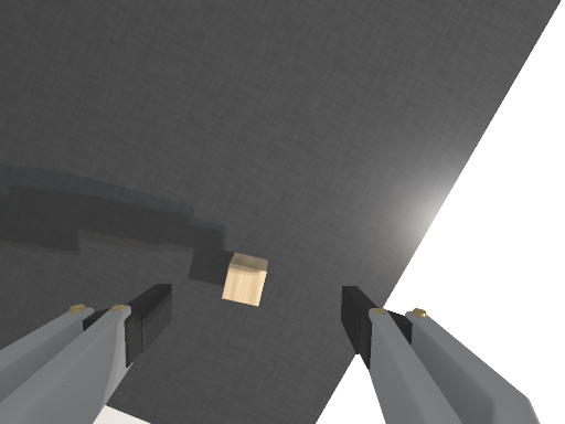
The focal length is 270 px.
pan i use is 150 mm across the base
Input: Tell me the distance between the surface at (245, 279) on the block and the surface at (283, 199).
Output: ~62 mm
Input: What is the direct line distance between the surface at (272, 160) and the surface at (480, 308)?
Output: Close to 198 mm.
